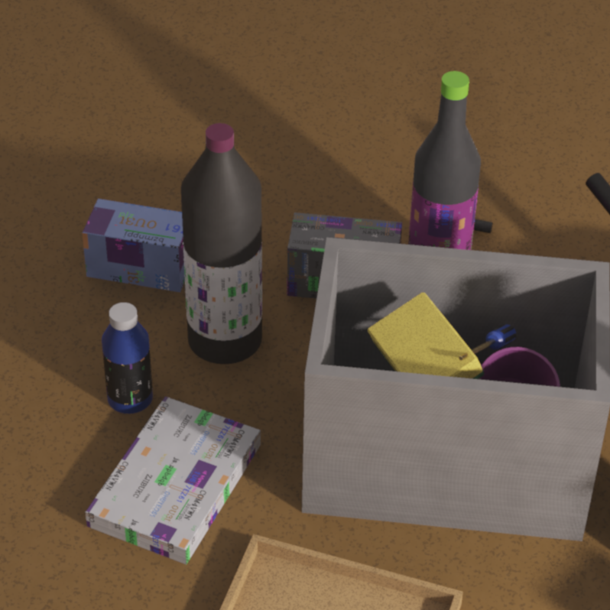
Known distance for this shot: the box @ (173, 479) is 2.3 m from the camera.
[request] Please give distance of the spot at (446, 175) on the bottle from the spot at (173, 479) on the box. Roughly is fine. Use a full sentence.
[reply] The Euclidean distance from the spot at (446, 175) on the bottle to the spot at (173, 479) on the box measures 0.6 m.
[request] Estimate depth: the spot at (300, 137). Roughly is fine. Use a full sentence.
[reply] Seen from the camera, the spot at (300, 137) lies at a depth of 2.9 m.
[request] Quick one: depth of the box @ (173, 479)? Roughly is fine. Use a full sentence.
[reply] The distance between the lens and the box @ (173, 479) is 2.3 m.
